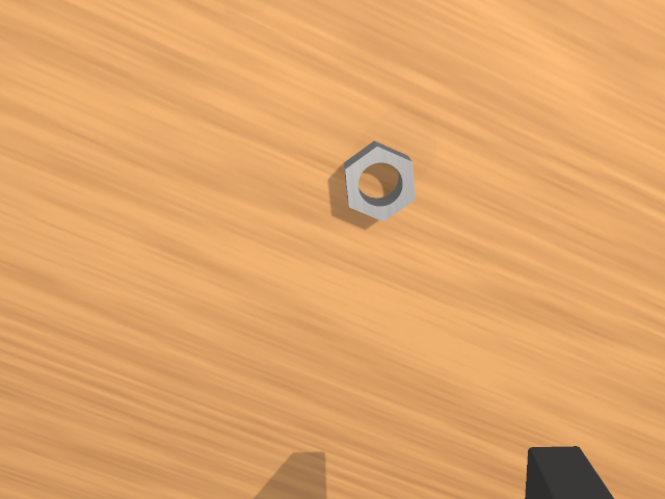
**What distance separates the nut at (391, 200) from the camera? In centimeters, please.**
Estimated at 17.2 centimetres.

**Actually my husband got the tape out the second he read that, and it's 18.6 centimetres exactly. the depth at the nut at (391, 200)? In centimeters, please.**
From what you told me, 18.6 centimetres.

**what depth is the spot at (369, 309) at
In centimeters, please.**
20.2 centimetres from the camera.

